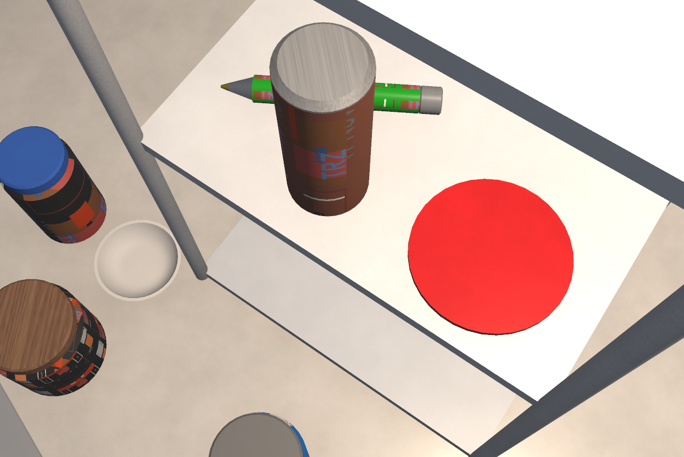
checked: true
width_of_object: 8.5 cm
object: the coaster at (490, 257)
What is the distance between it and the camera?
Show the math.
Actual size ≈ 8.5 cm, as given
Edge pixels: (409, 238), (572, 276)
Size in pixels = √((572 − 409)² + (276 − 238)²) = 167 px
Focal length ≈ 780 px
Depth = focal length × actual size / size in pixels = 780 × 8.5 / 167 = 39.7 cm
